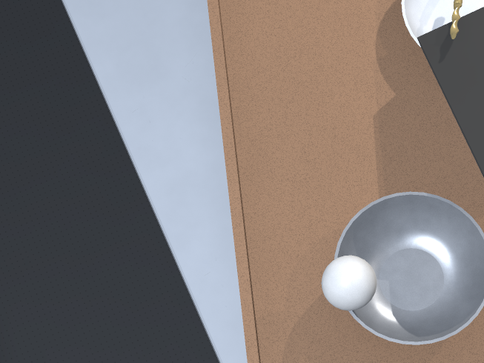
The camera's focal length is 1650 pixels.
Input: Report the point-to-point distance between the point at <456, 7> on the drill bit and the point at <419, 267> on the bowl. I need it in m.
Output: Around 0.27 metres.
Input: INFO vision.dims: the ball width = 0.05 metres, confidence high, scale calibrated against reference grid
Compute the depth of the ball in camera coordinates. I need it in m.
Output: Around 1.52 metres.
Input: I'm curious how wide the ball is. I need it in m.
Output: 0.05 metres.
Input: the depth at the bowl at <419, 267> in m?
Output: Around 1.62 metres.
